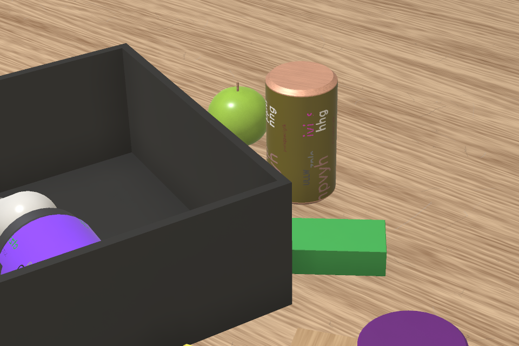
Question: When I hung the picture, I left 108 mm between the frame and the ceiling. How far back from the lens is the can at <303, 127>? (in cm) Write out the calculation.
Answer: Actual size ~ 13.4 cm
Edges: (301, 61), (301, 204)
Size in the image = 204 - 61 = 143 px
Focal length ~ 1110 px
Depth = focal length * actual size / size in the image = 1110 * 13.4 / 143 = 104.0 cm
